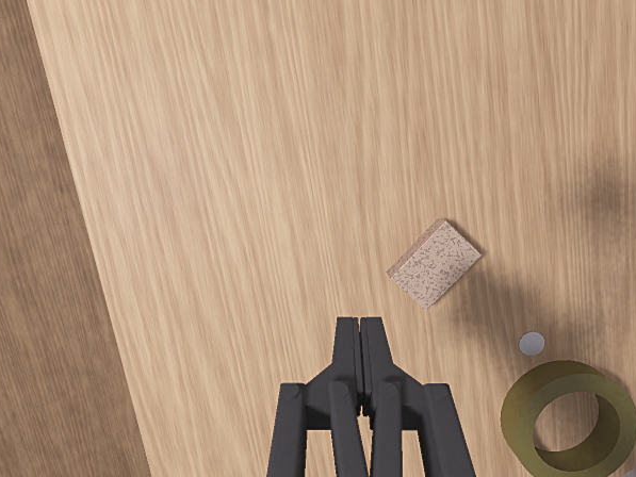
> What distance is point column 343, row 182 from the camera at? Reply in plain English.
Close to 29.8 cm.
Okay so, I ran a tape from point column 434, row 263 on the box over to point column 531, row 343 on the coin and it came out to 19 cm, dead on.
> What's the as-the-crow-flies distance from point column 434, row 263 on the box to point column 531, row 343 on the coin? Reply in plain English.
19 cm, as you mentioned.
